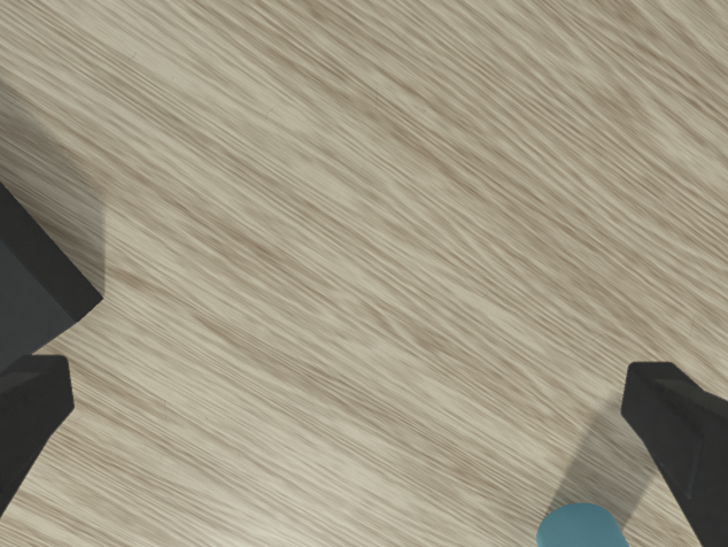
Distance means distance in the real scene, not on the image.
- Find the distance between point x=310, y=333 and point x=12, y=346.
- The Euclidean distance from point x=310, y=333 to point x=12, y=346 measures 10.9 centimetres.
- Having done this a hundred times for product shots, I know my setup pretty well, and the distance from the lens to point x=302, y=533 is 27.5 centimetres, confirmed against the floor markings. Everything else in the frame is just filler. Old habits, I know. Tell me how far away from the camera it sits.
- Point x=302, y=533 is at a depth of 27.5 centimetres.
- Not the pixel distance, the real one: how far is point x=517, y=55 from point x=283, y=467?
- Measured point to point, point x=517, y=55 and point x=283, y=467 are 19.1 centimetres apart.
